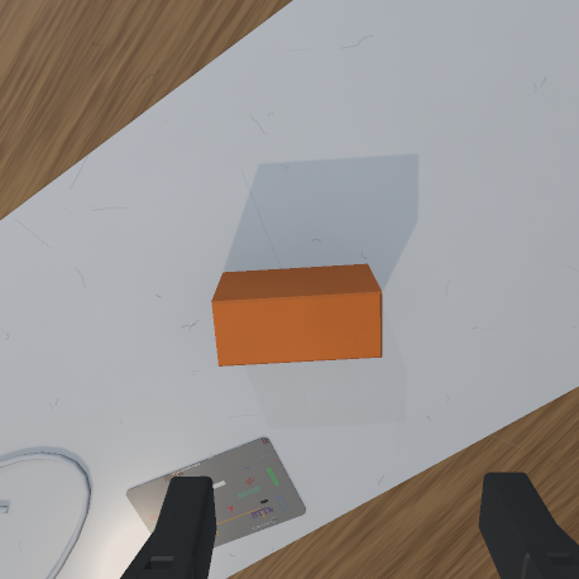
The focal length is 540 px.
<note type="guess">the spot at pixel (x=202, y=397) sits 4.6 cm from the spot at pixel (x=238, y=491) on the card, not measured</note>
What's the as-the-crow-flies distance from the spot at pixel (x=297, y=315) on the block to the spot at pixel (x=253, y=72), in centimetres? 10.5 cm or so.
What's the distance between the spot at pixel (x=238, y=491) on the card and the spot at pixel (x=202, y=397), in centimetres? About 5.9 cm.
